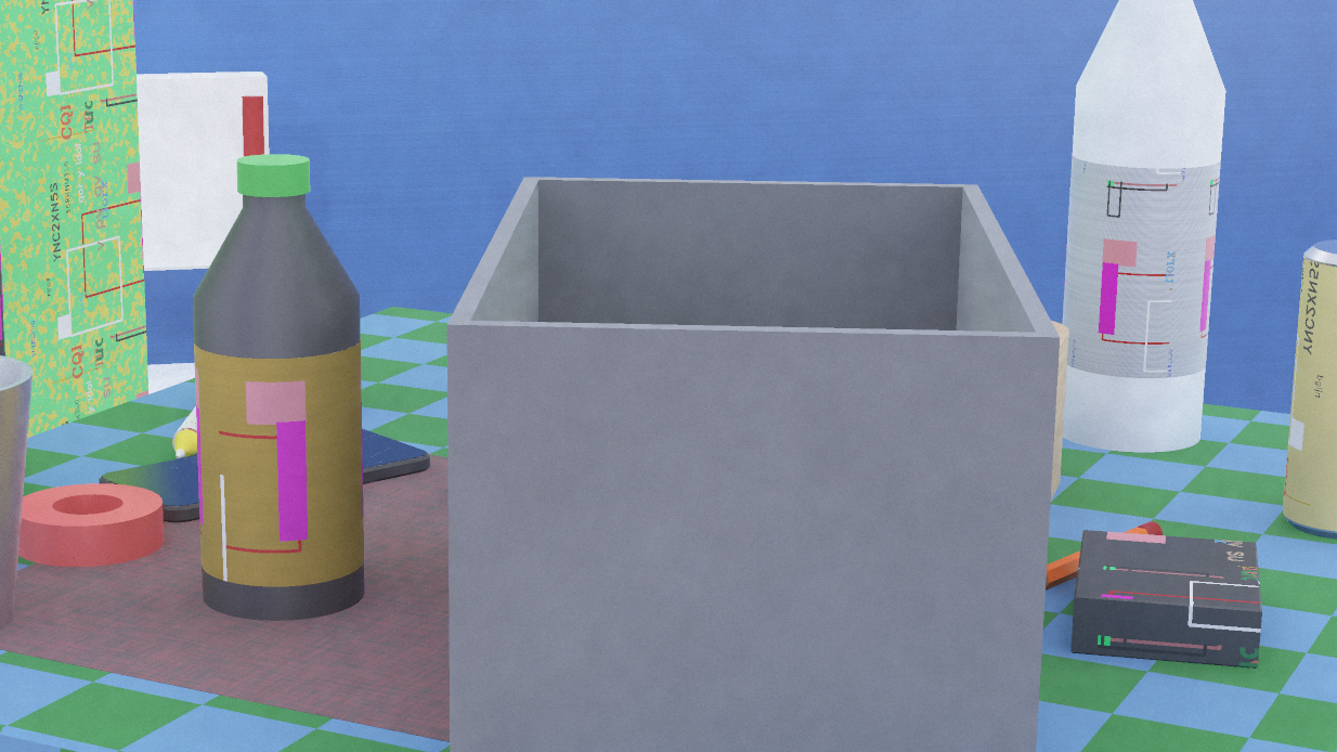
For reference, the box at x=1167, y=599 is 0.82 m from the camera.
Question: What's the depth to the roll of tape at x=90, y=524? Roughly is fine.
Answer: 0.91 m

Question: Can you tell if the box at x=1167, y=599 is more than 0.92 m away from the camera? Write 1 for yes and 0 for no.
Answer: 0

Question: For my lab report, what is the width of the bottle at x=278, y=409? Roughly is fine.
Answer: 0.06 m

